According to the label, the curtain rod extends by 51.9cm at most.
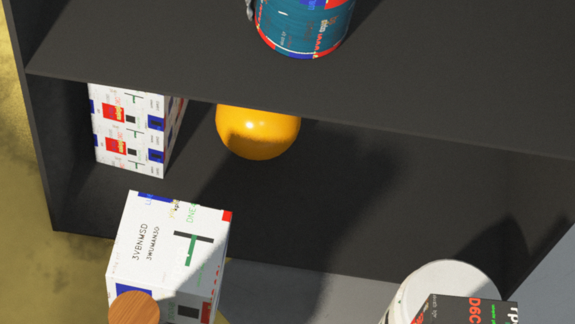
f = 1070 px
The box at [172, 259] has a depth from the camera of 75.4cm.
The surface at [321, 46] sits 72.6cm from the camera.
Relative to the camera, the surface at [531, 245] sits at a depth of 90.8cm.
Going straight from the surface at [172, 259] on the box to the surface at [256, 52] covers 15.8cm.
